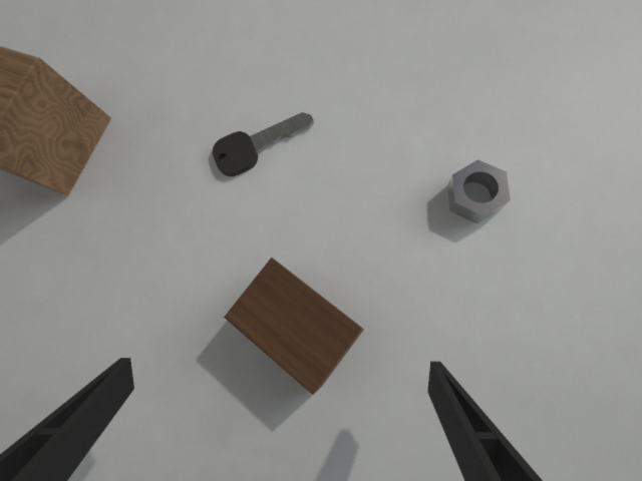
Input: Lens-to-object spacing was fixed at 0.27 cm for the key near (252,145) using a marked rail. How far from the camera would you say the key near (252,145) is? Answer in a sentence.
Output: It looks closer to 16.5 cm, so I'd double-check that 0.27 cm.
